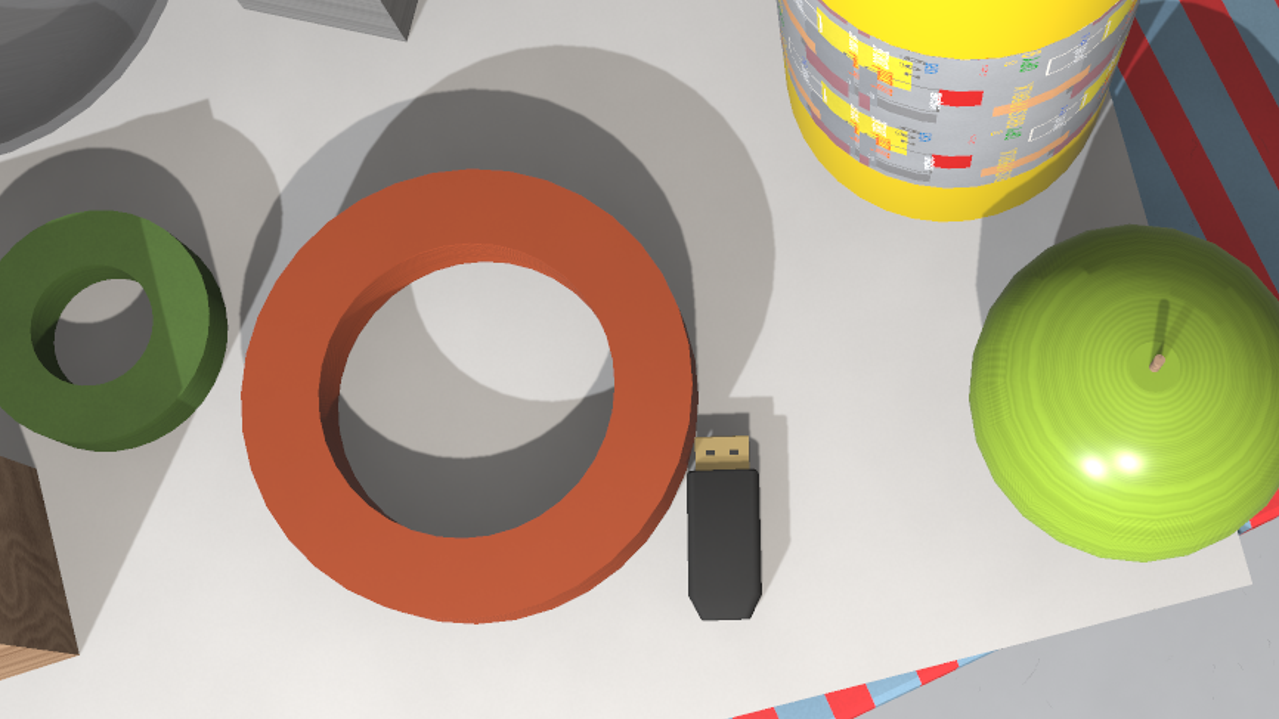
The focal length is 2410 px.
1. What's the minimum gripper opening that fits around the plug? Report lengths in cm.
1.9 centimeters
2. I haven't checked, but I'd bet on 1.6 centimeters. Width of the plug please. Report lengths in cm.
1.9 centimeters
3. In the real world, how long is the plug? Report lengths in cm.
4.7 centimeters
